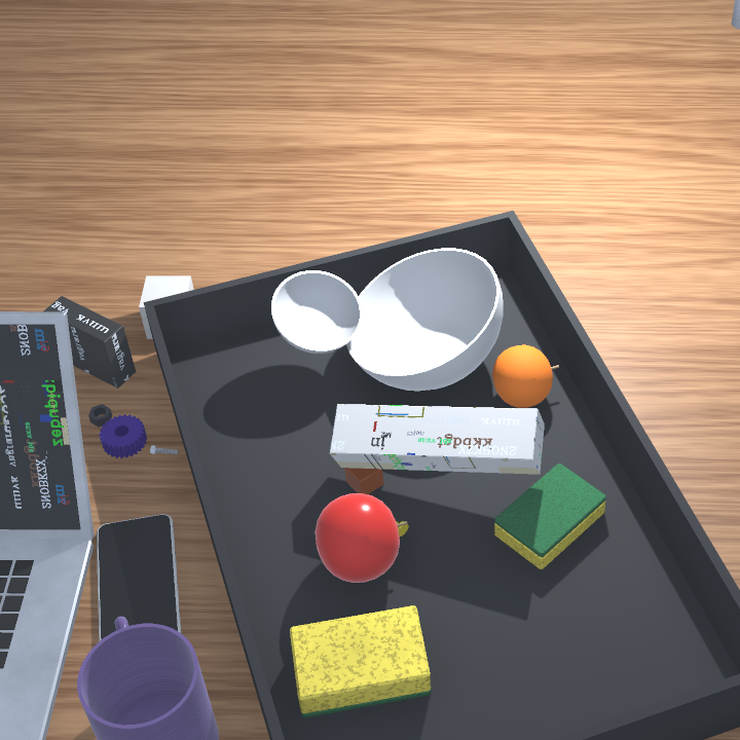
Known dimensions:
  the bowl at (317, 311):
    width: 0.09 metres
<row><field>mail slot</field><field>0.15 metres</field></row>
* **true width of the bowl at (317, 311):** 0.09 metres
